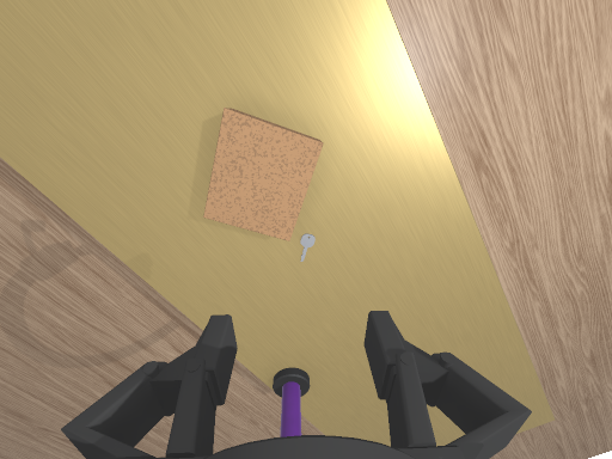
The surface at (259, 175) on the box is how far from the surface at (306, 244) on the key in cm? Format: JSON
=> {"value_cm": 16.4}
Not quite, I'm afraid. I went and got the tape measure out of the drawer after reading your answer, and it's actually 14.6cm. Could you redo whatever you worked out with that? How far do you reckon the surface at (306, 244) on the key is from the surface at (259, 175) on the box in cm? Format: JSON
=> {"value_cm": 14.6}
